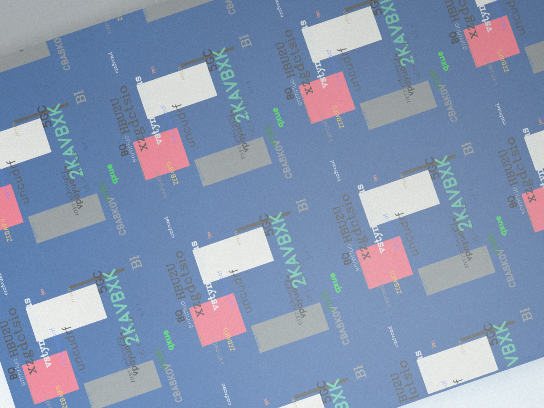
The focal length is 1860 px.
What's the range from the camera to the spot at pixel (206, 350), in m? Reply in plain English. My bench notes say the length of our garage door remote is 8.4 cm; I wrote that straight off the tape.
It's about 0.669 m away.

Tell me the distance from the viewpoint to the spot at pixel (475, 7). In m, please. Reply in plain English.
I'd say 0.679 m.

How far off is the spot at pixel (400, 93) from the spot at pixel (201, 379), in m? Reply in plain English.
That's roughly 0.126 m.

